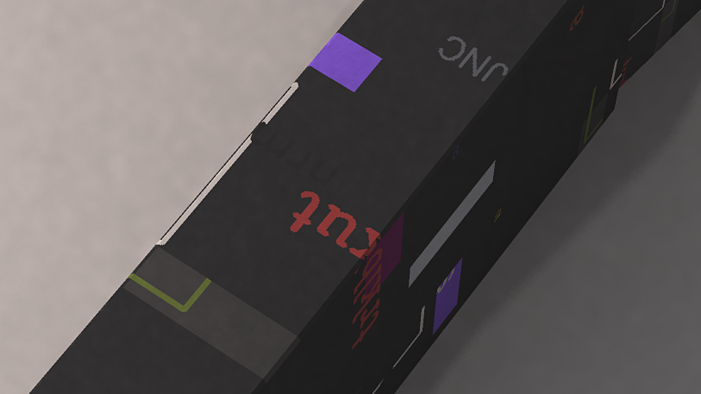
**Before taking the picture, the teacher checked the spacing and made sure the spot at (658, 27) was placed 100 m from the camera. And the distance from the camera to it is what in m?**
It looks closer to 0.621 m, so I'd double-check that 100 m.

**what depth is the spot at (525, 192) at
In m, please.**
around 0.59 m

